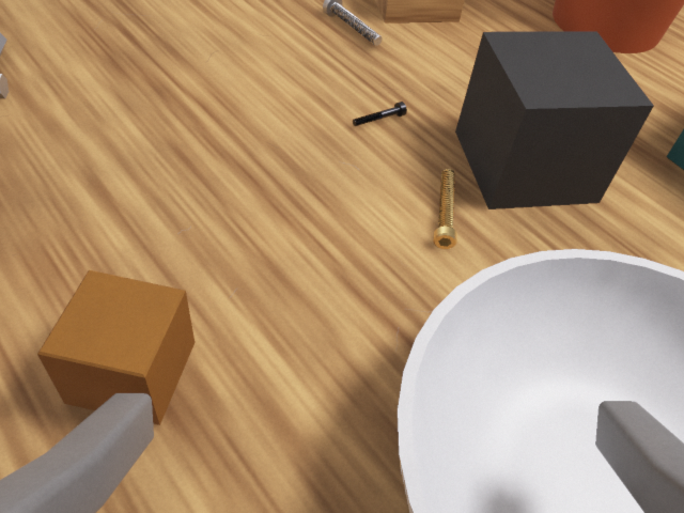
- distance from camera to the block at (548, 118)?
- about 7.6in
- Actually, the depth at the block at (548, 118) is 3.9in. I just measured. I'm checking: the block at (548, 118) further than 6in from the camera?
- no
